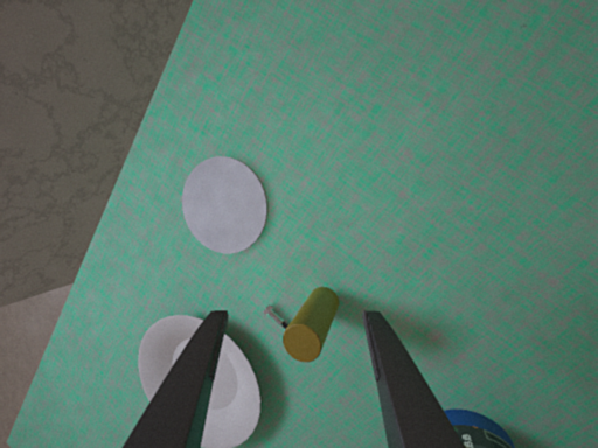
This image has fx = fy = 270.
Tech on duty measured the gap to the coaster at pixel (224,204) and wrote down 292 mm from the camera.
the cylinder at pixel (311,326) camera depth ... 204 mm.
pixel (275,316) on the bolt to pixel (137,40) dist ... 647 mm.
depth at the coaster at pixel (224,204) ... 292 mm.
